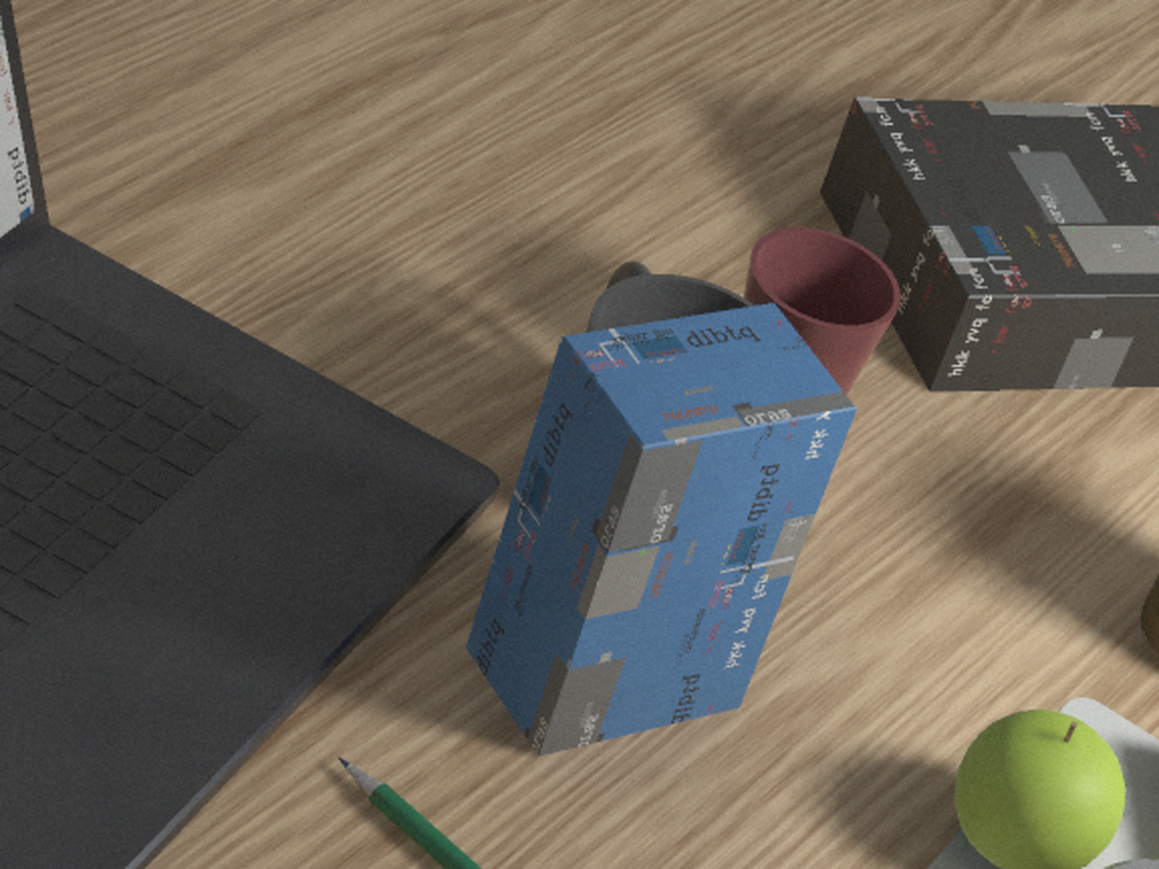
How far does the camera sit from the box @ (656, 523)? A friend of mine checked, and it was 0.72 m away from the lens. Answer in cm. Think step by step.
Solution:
Depth = 72.0 cm (from the question)
So the depth is 72.0 cm.
